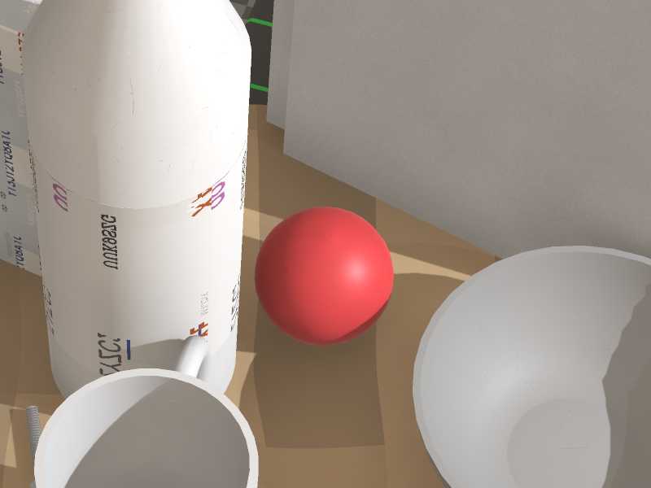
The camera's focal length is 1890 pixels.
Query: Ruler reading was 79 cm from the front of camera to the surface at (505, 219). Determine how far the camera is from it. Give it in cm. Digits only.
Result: 79
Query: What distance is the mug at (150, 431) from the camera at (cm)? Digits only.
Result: 68
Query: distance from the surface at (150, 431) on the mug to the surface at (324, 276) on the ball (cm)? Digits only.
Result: 10
